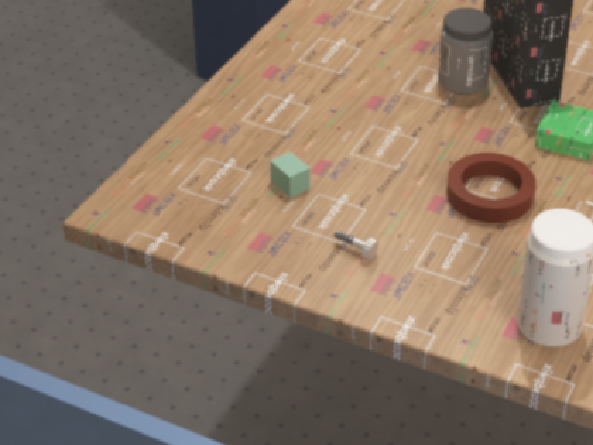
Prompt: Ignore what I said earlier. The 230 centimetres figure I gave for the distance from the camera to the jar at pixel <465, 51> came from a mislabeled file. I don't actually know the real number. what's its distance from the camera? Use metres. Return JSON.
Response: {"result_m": 1.742}

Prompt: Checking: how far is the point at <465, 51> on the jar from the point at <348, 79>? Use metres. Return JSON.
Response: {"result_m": 0.177}

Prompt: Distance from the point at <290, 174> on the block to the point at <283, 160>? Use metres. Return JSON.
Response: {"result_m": 0.03}

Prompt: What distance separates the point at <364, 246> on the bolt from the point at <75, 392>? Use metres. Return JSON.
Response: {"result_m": 0.45}

